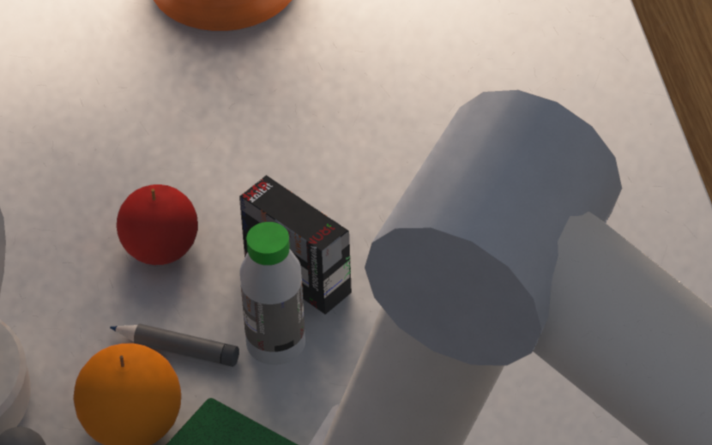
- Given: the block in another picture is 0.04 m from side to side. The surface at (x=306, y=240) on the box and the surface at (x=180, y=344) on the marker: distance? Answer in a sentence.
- The vector from the surface at (x=306, y=240) on the box to the surface at (x=180, y=344) on the marker has a length of 0.12 m.
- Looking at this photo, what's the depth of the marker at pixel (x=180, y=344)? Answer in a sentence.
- The scene depth at the marker at pixel (x=180, y=344) is 1.8 m.
